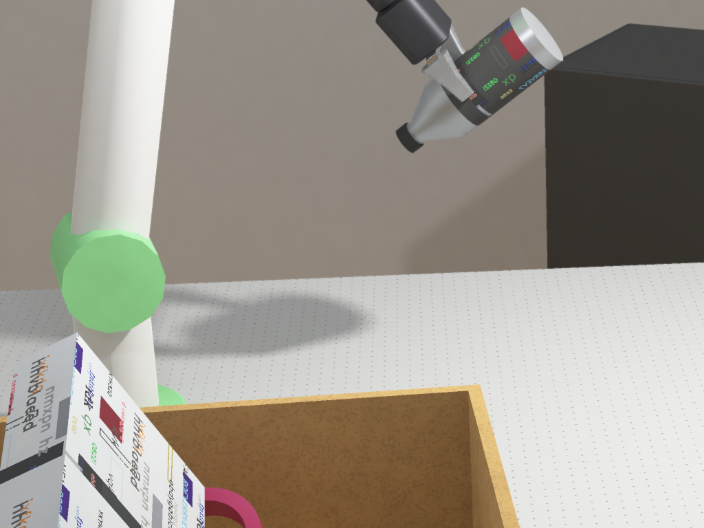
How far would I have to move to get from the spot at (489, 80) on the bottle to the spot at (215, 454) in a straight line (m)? 0.51
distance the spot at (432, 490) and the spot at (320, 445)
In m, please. 0.11
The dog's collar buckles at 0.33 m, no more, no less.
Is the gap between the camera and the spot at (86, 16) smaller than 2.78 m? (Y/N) N
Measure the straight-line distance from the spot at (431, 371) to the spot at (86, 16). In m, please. 2.15
